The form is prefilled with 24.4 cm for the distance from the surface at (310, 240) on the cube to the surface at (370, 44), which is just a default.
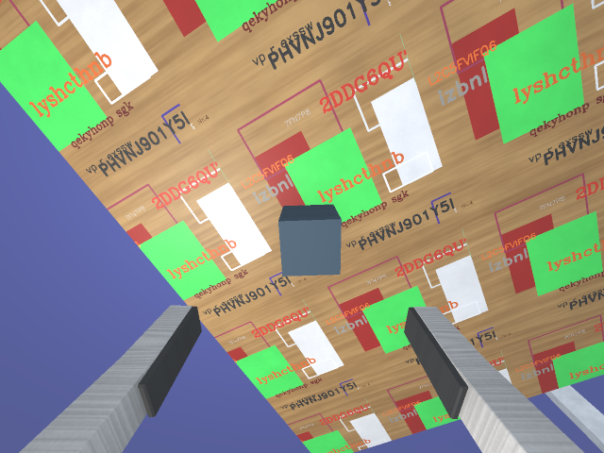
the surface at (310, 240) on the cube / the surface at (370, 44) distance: 17.4 cm.
